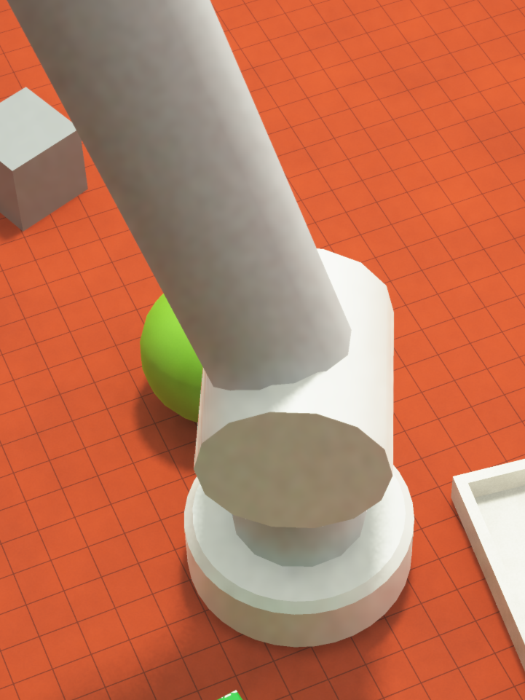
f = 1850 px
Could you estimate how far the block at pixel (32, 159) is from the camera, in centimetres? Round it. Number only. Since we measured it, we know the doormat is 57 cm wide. 95
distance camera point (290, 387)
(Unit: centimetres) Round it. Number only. 70
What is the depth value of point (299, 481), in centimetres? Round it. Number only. 73
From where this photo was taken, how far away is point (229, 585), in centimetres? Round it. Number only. 80
